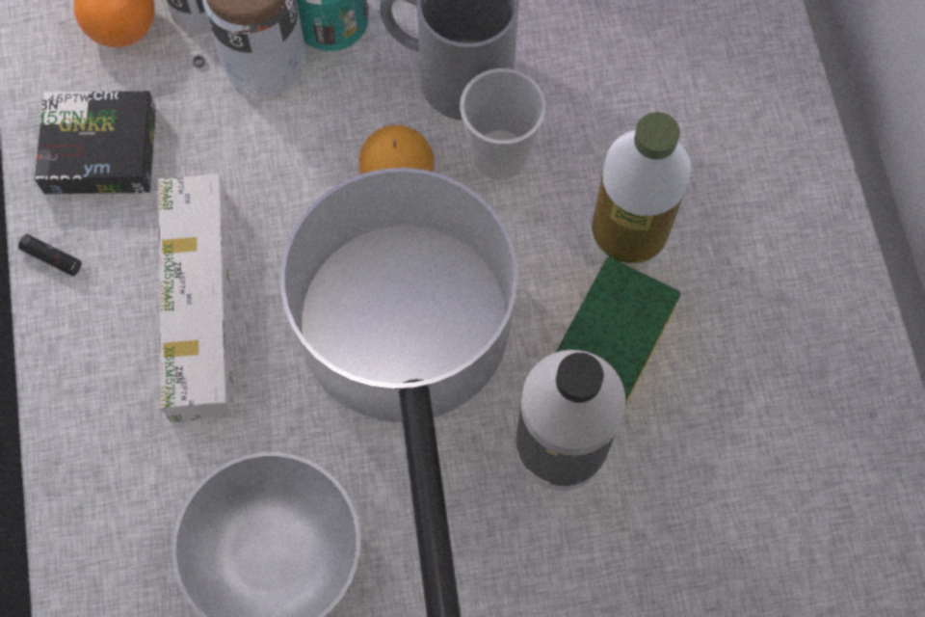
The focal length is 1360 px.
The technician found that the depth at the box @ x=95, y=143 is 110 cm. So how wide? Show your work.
Distance ≈ 110.0 cm, as given
Edges: (39, 143), (154, 141)
Size in pixels = sqrt((154 - 39)^2 + (143 - 141)^2) = 115 px
True size = distance * size in pixels / focal length = 110.0 * 115 / 1360 = 9.3 cm
